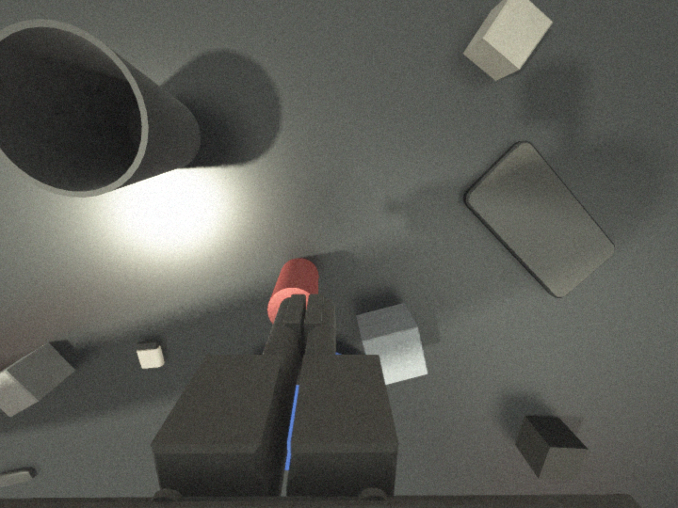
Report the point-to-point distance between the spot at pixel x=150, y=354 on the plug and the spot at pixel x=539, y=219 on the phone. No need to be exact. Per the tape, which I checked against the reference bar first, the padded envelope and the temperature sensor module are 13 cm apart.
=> Around 37 cm.
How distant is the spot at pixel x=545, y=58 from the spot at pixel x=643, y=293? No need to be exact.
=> Around 25 cm.
